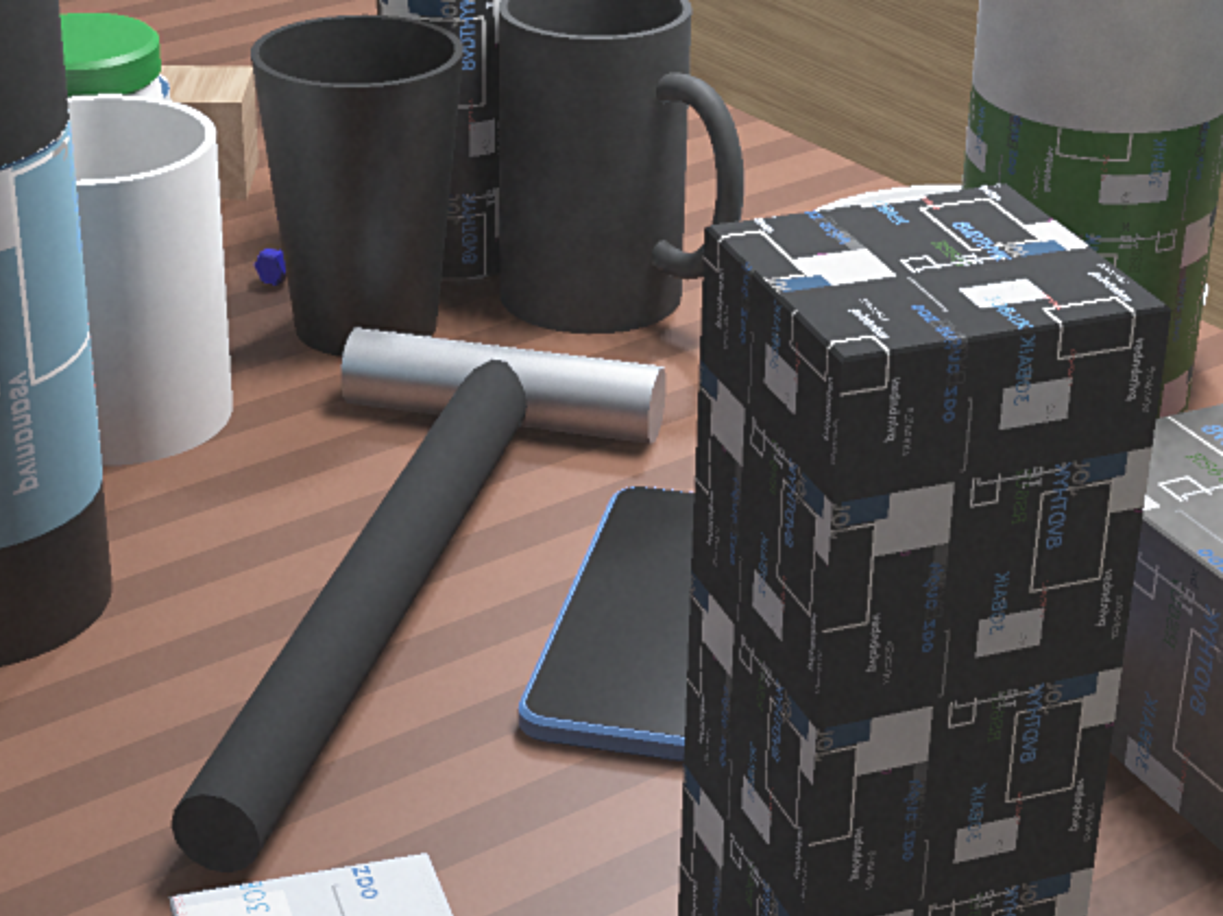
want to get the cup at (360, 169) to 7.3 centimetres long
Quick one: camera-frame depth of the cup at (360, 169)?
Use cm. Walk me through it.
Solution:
True span ~ 11.8 cm
Edge pixels: (351, 17), (402, 333)
Span in the image = sqrt((402 - 351)**2 + (333 - 17)**2) = 320 px
Focal length ~ 2580 px
Distance from the camera = focal length * true span / span in the image = 2580 * 11.8 / 320 = 95.1 cm
